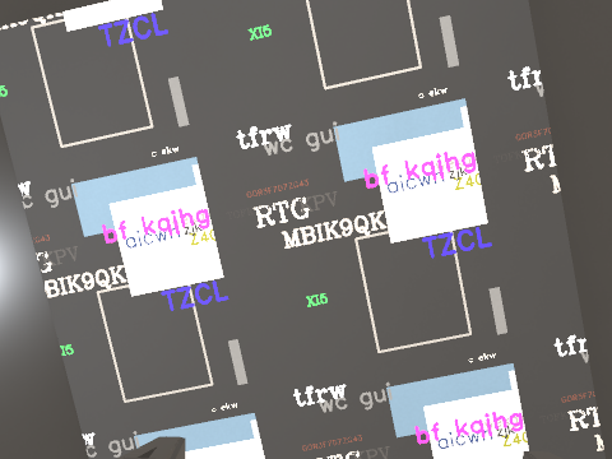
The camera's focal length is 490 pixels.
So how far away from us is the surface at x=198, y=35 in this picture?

~5 inches

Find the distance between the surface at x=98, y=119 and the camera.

~5.1 inches

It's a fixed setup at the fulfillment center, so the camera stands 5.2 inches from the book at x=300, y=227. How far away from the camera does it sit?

5.2 inches

